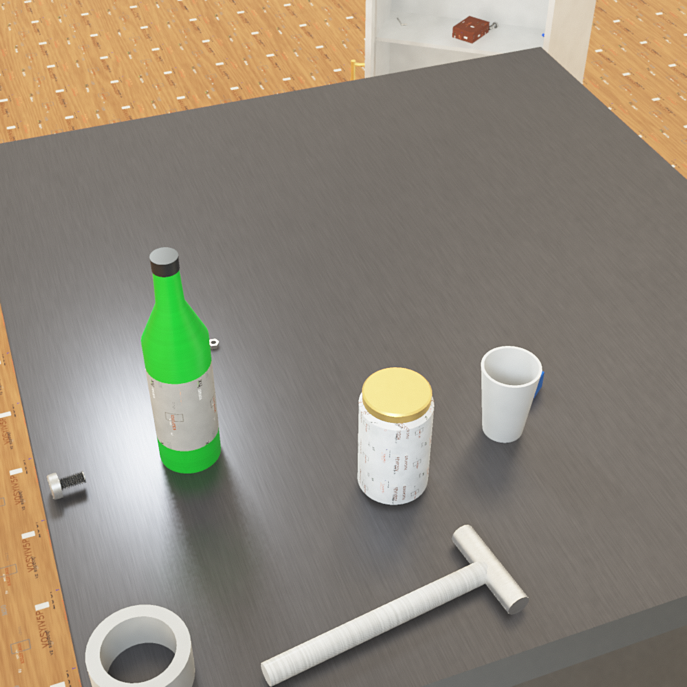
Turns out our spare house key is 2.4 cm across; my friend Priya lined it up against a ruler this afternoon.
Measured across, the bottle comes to 7.3 cm.
